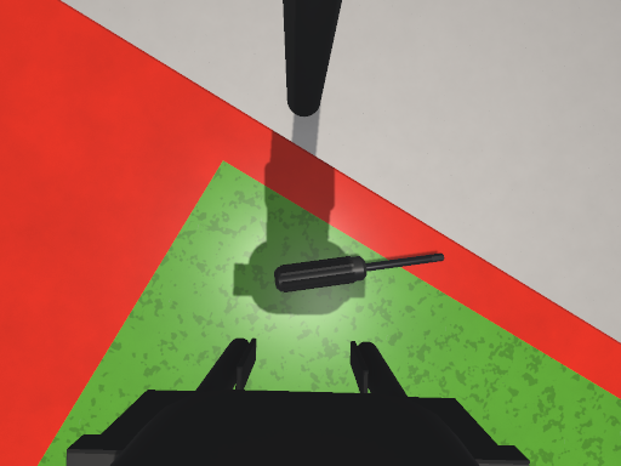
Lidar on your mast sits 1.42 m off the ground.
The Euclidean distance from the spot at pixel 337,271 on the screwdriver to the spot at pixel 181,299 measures 0.12 m.
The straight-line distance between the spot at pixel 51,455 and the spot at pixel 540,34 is 1.29 m.
